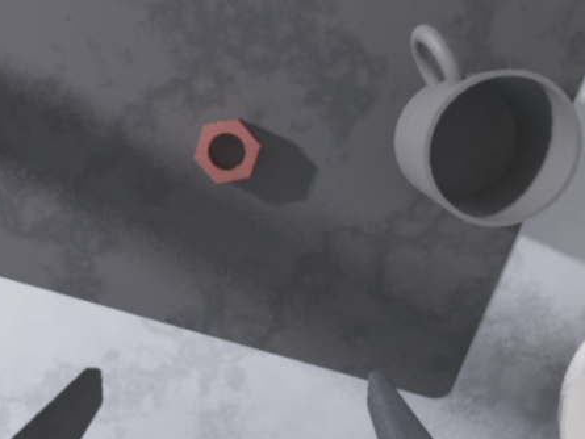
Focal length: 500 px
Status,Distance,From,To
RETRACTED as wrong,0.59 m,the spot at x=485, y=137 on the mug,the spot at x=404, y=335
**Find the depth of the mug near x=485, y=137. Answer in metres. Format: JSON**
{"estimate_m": 0.34}

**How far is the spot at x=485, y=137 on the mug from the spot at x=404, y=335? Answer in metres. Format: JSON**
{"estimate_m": 0.155}

